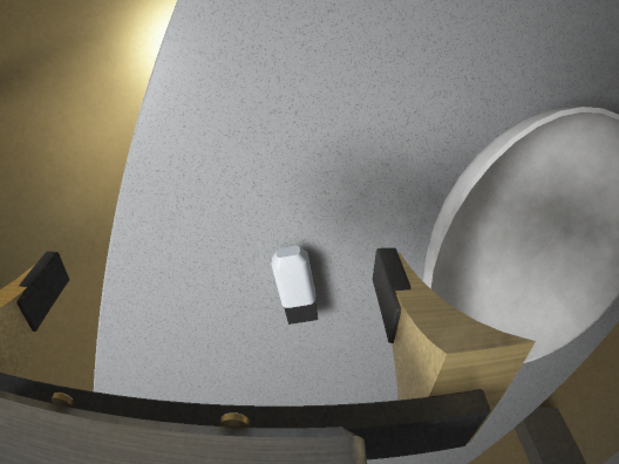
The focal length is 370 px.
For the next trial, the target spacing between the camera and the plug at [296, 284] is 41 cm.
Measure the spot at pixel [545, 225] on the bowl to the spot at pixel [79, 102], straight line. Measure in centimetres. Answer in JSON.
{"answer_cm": 101.2}
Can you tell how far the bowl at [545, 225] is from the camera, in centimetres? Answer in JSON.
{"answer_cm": 25.3}
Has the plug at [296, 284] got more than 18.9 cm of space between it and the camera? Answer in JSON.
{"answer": true}
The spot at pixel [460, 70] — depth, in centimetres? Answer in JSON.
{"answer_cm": 19.9}
